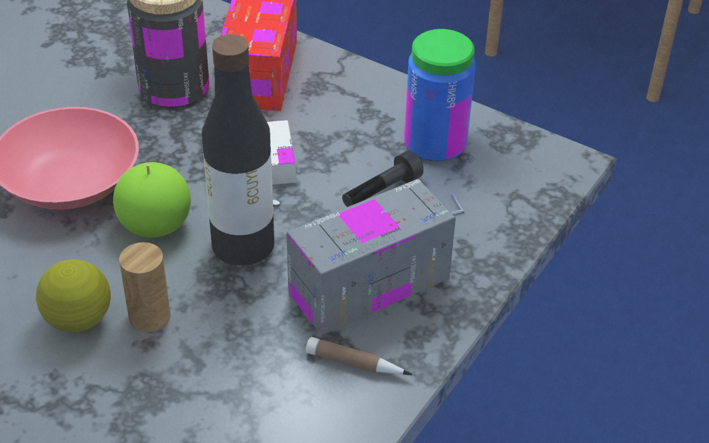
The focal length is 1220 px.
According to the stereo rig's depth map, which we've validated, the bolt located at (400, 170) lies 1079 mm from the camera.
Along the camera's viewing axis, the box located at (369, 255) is 932 mm out.
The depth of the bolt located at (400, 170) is 1079 mm.
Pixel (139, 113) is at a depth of 1161 mm.
